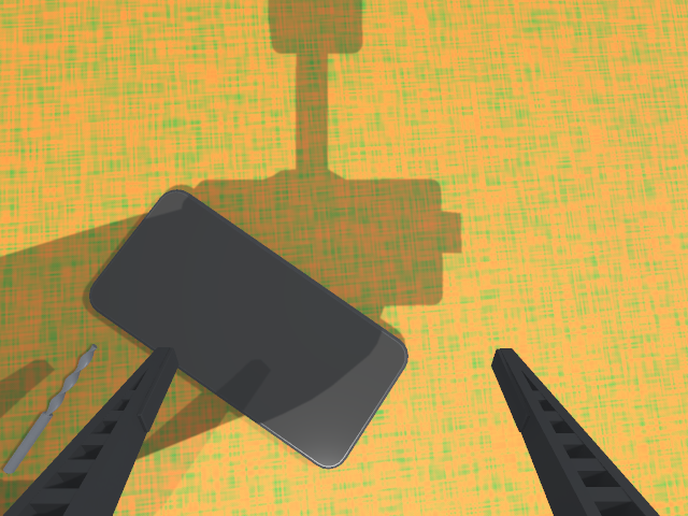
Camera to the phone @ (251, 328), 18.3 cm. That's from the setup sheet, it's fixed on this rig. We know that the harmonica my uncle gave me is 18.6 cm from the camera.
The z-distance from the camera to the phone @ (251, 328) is 18.3 cm.
